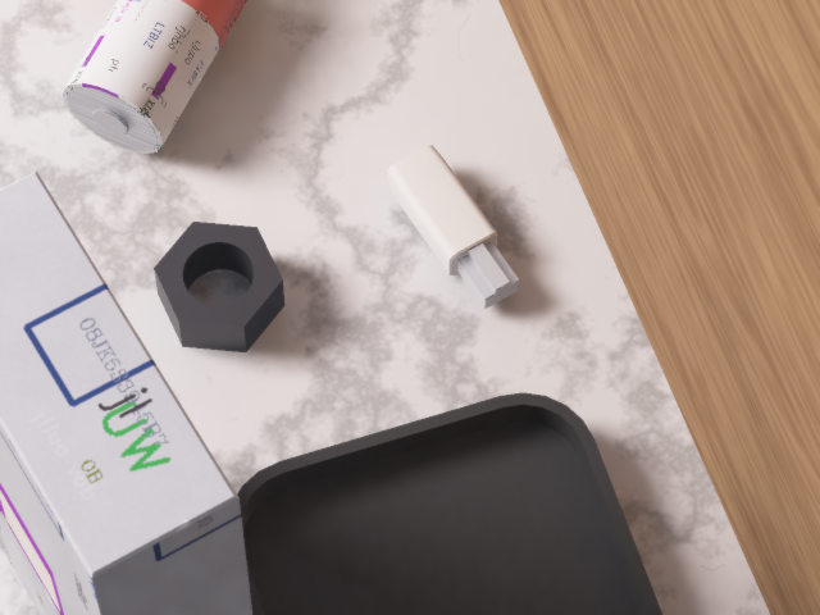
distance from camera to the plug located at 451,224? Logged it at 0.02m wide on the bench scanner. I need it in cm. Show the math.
True span ≈ 2.0 cm (given)
Endpoints: (430, 245), (480, 210)
Span in pixels = √((480 - 430)² + (245 - 210)²) = 61 px
Focal length ≈ 2970 px
Depth = focal length · true span / span in pixels = 2970 · 2.0 / 61 = 97.4 cm
